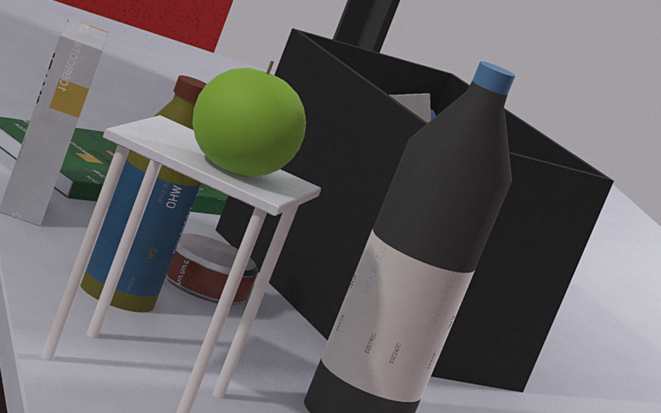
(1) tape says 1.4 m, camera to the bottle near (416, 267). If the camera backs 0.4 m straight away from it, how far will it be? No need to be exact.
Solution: 1.8 m.
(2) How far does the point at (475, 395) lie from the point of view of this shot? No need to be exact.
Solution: 1.6 m.
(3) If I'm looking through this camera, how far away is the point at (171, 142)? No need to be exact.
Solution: 1.3 m.
